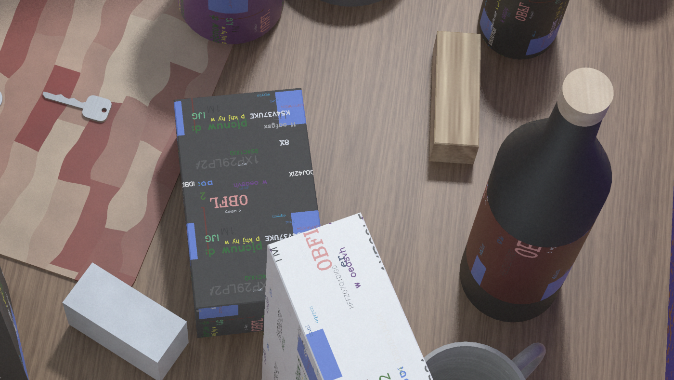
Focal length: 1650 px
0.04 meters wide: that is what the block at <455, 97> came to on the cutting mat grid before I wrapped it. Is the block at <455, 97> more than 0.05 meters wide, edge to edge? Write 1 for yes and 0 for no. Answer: 0
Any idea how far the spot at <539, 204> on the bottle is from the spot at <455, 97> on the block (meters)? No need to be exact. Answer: 0.25
